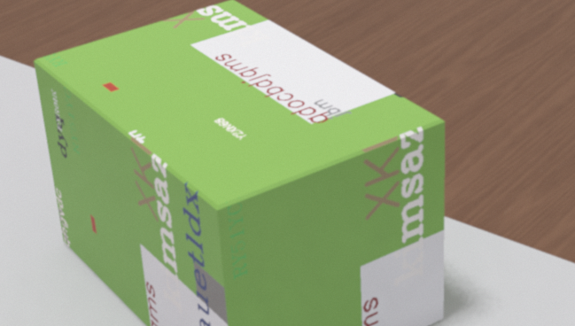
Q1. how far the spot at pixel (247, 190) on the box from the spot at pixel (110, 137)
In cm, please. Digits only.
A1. 6

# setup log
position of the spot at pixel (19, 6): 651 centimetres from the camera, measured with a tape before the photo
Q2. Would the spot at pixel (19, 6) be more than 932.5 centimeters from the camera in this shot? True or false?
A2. False.

